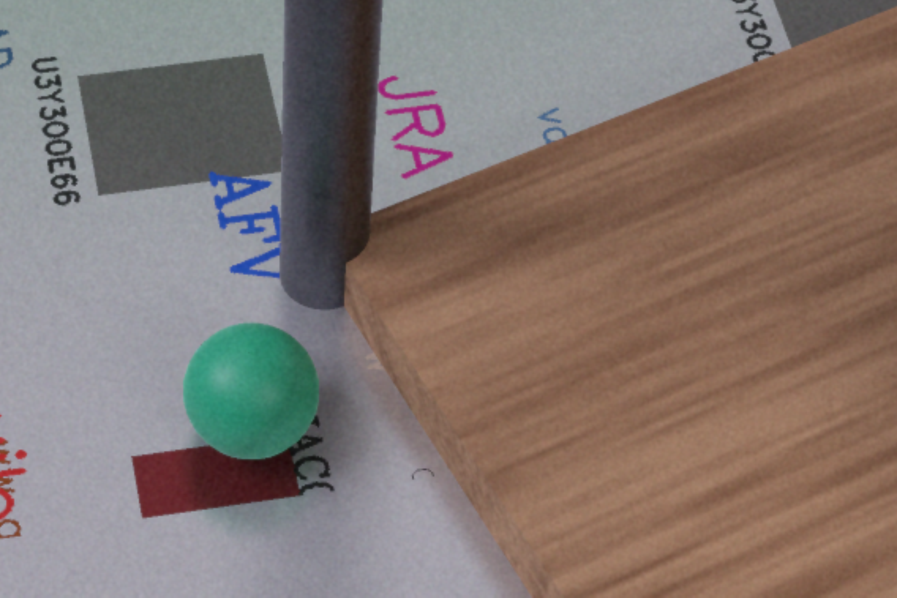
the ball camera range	61.2 cm
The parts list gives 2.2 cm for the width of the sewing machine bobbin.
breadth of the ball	2.9 cm
